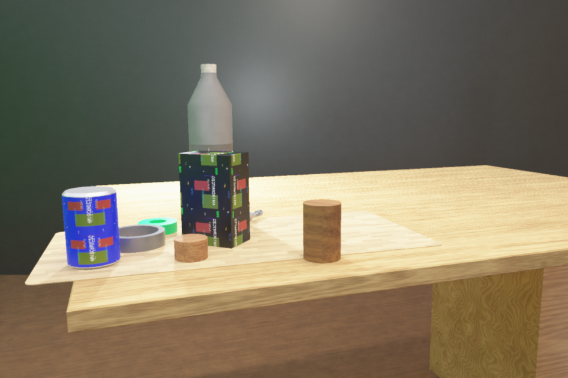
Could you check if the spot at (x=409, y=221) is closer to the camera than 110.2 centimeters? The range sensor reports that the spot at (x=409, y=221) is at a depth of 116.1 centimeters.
No
